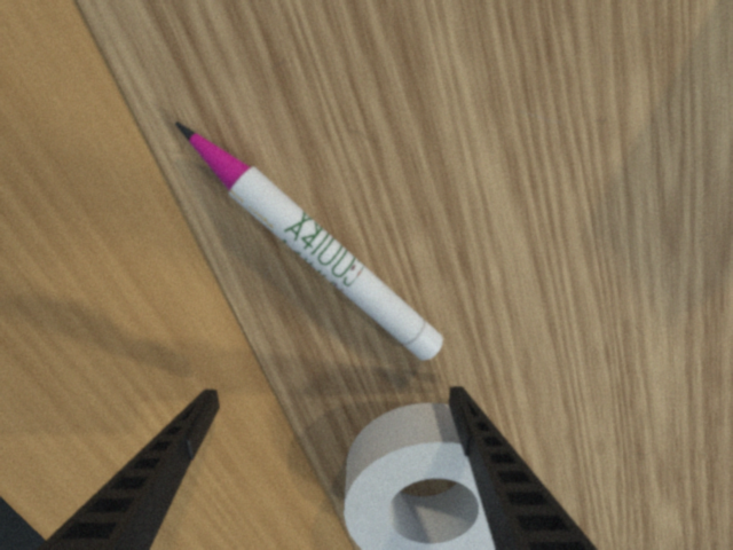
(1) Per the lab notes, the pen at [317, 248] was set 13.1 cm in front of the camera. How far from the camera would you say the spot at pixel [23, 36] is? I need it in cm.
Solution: The camera is 12.1 cm from the spot at pixel [23, 36].
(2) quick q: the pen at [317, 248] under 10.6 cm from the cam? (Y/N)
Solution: N
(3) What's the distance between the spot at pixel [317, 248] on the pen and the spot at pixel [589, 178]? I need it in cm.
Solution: Straight line: 10.3 cm.
